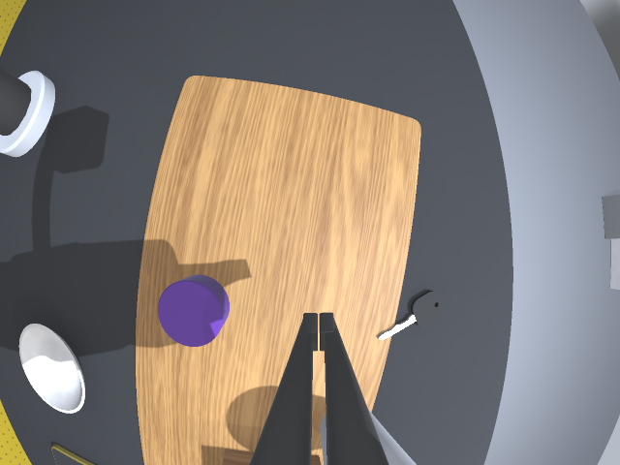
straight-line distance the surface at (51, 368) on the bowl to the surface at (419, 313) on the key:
13.4 inches
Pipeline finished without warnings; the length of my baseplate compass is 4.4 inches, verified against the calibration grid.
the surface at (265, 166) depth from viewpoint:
7.8 inches
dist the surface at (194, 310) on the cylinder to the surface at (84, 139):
7.1 inches
